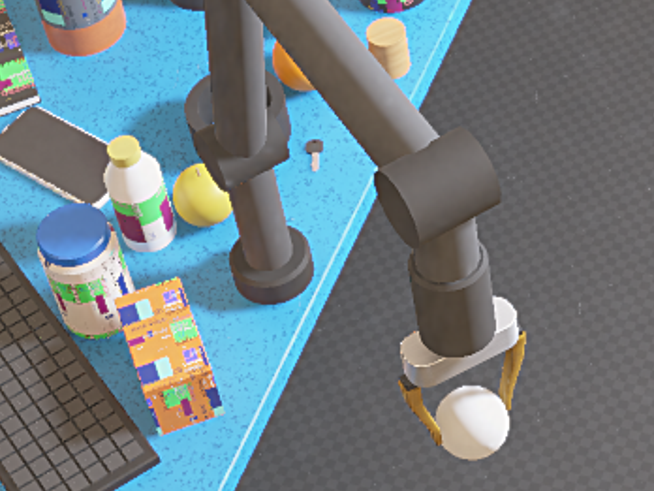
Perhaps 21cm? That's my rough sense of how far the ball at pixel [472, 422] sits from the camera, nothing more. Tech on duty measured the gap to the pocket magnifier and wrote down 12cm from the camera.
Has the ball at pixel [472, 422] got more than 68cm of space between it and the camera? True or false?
true
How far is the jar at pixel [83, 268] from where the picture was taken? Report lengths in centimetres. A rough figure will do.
184
